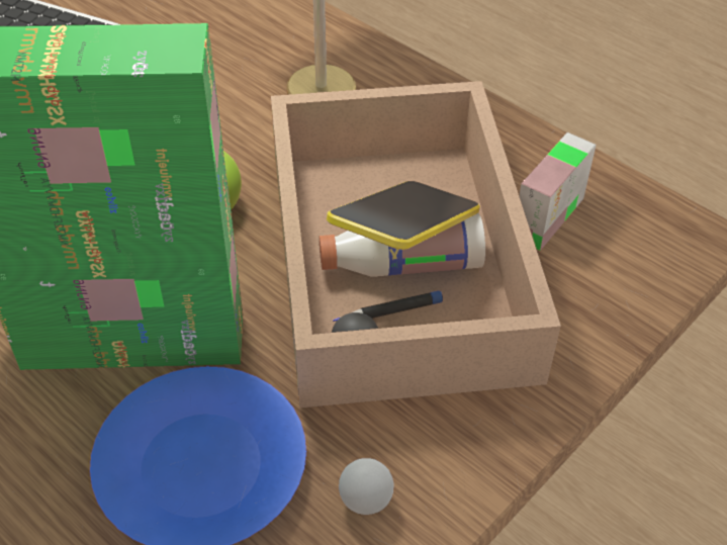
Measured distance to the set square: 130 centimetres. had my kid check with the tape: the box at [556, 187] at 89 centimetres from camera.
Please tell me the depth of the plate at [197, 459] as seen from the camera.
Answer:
78 centimetres
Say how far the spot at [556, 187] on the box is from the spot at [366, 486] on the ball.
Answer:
32.2 centimetres
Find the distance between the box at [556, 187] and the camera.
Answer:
89 centimetres
